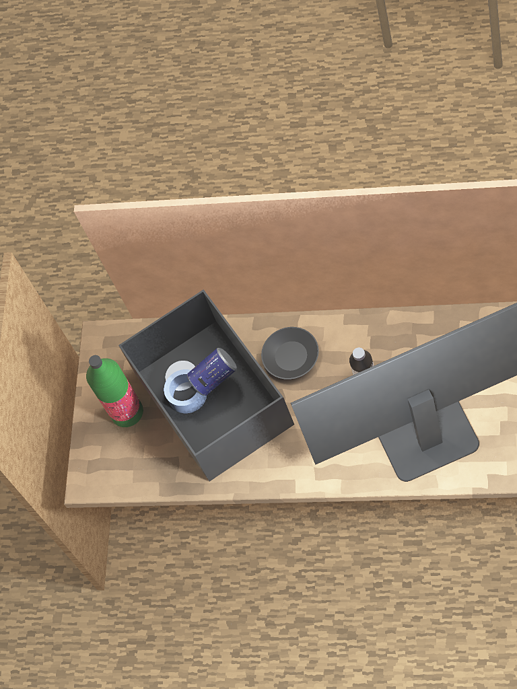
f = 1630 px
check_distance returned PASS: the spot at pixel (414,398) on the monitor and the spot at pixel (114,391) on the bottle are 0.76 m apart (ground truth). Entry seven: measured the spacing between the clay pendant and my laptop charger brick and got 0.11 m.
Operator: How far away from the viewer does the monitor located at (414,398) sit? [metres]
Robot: It's 3.79 m away.
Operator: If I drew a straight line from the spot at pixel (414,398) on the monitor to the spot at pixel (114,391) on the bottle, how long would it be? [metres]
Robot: It's 0.76 m, as stated.
